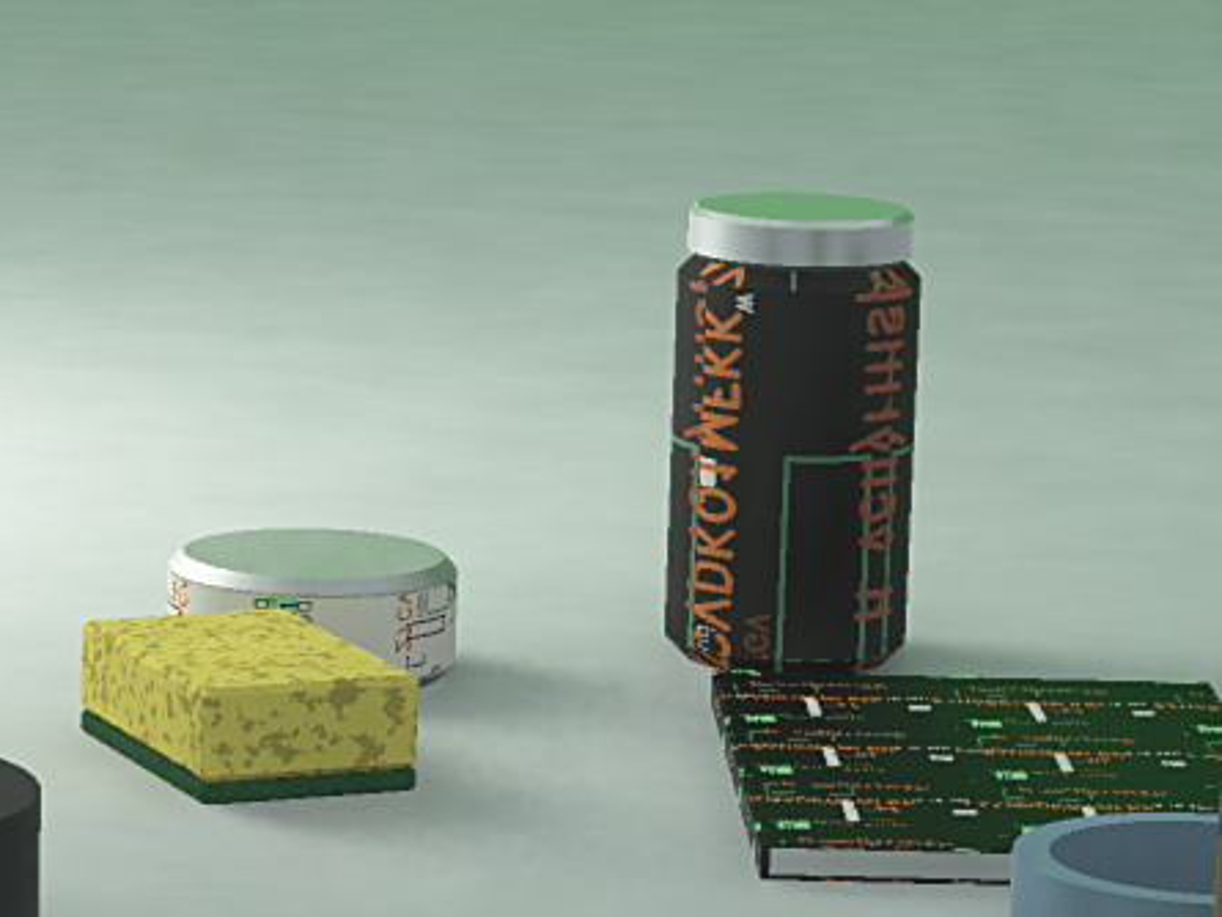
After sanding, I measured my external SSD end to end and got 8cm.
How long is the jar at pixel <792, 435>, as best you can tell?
14cm.

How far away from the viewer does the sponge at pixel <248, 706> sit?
159cm.

